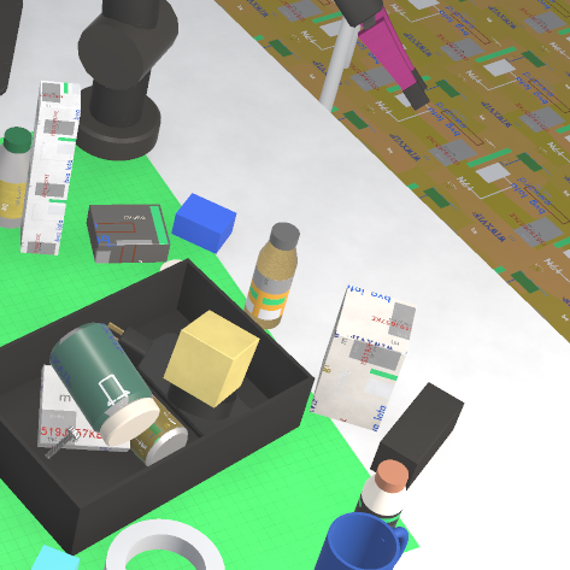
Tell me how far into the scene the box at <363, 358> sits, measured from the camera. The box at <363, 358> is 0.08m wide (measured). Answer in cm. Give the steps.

True size ≈ 8.0 cm (your figure)
Endpoints: (326, 347), (400, 369)
Apparent size = √((400 - 326)² + (369 - 347)²) = 77 px
Focal length ≈ 1700 px
Distance from the camera = focal length × true size / apparent size = 1700 × 8.0 / 77 = 176.6 cm
